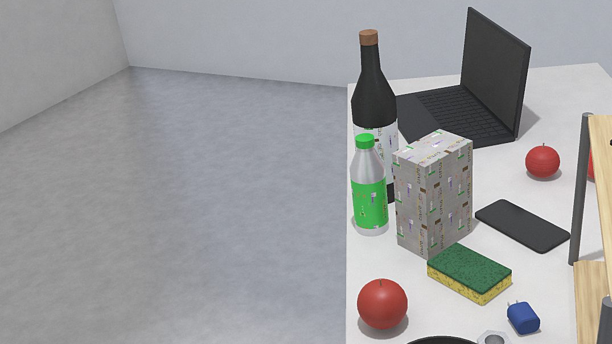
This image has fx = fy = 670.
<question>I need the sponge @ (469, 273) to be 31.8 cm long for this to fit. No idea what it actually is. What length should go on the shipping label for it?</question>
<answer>I'd say 11.1 cm.</answer>
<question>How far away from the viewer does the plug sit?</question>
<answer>86 cm.</answer>
